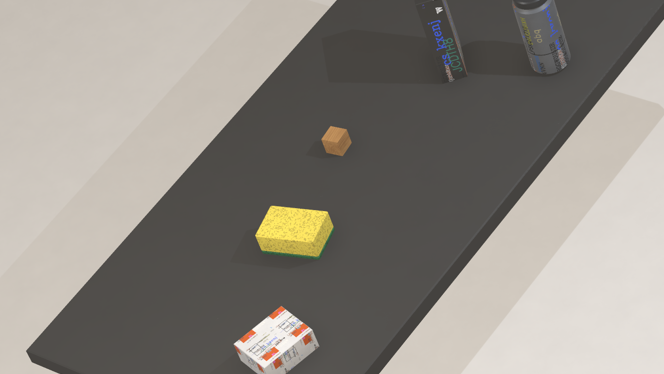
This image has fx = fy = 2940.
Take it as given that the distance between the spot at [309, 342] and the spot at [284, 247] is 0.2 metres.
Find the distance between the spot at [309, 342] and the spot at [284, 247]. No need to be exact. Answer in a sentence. I get 0.2 metres.
